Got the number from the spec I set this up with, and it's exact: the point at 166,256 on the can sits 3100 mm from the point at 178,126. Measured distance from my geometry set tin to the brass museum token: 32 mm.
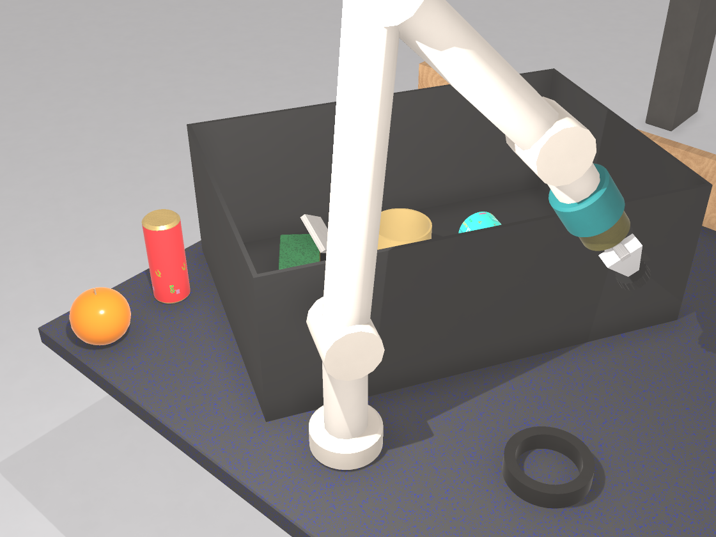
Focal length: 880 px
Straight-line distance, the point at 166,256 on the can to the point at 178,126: 3100 mm.
